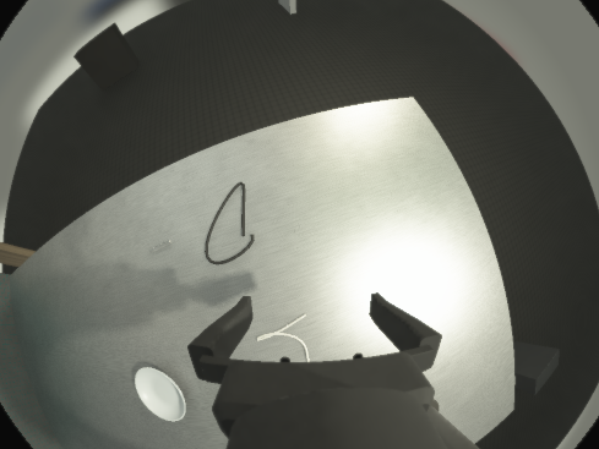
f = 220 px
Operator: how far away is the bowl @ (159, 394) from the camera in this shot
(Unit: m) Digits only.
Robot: 0.273
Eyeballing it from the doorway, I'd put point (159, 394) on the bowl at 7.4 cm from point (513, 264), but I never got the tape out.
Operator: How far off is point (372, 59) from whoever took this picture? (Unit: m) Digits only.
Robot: 1.336
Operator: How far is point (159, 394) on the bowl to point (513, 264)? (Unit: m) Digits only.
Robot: 1.796
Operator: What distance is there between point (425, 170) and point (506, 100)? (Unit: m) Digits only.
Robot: 2.426
